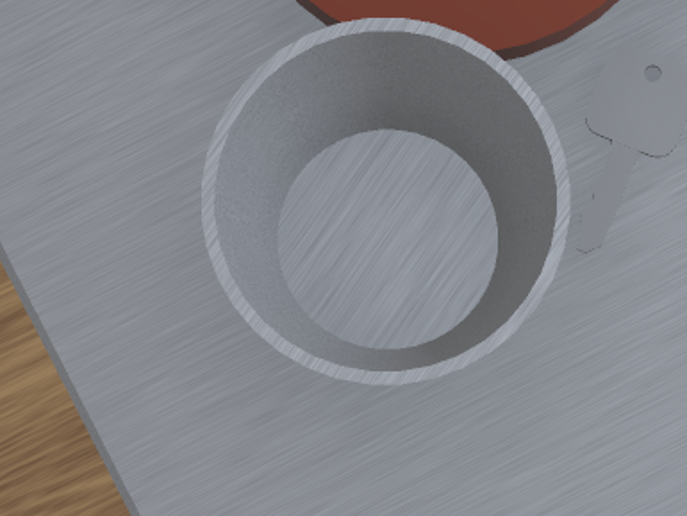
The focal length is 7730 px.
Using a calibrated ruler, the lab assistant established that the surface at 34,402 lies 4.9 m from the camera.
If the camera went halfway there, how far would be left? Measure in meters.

2.45

